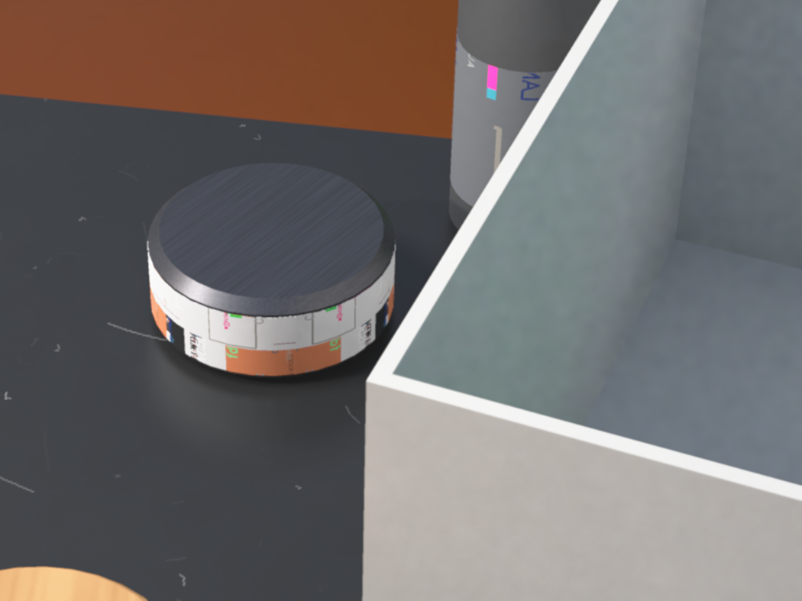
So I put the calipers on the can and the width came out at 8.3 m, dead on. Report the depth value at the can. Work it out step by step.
8.3 m can't be right, so I'll go by the picture.
True size ≈ 8.3 cm
Edge pixels: (149, 270), (394, 270)
Size in the image = 394 - 149 = 245 px
Focal length ≈ 2180 px
Distance from the camera = focal length · true size / size in the image = 2180 · 8.3 / 245 = 73.9 cm
